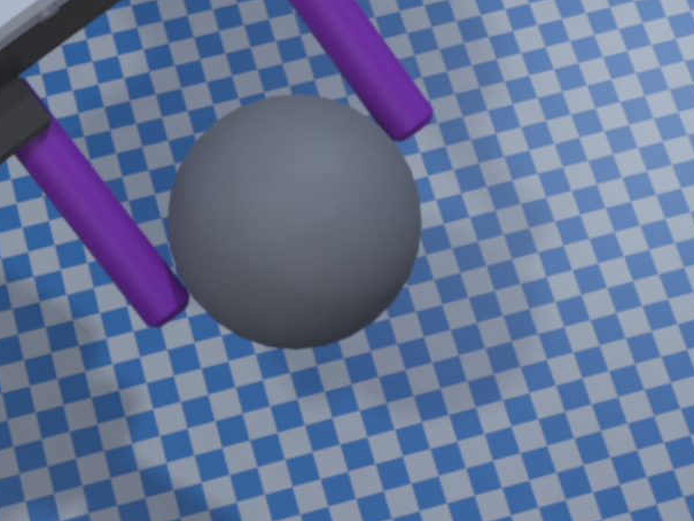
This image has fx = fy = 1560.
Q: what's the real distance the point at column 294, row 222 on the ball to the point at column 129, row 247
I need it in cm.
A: 3.9 cm.
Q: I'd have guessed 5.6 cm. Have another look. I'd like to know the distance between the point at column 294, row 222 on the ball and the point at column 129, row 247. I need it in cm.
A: 3.9 cm.
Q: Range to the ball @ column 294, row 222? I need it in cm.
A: 31.9 cm.
